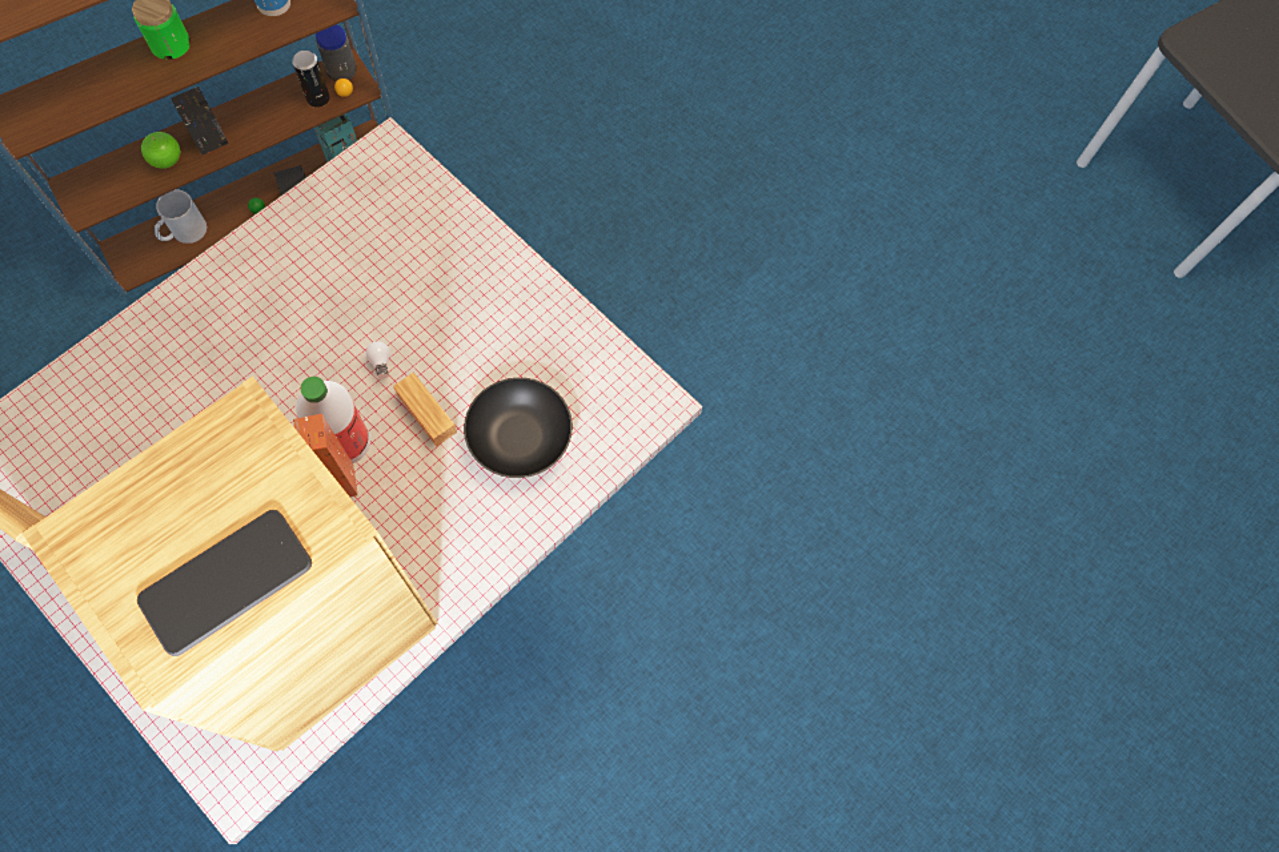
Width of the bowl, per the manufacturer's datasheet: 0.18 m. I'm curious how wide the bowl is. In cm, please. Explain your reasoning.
True size = 18.0 cm (as stated)
Answer: 18.0 cm
